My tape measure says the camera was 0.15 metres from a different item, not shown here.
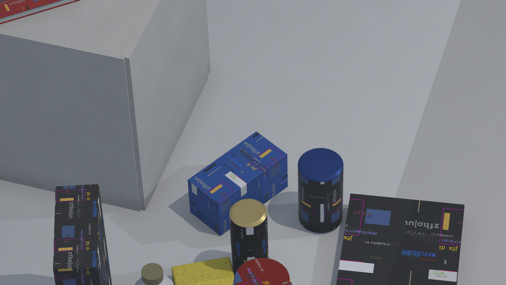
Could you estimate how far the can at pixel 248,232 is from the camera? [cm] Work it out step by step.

Actual span ≈ 5.2 cm
Edge pixels: (230, 237), (267, 235)
Span in the image = √((267 - 230)² + (237 - 235)²) = 37 px
Focal length ≈ 1790 px
Distance = focal length × actual span / span in the image = 1790 × 5.2 / 37 = 251.6 cm
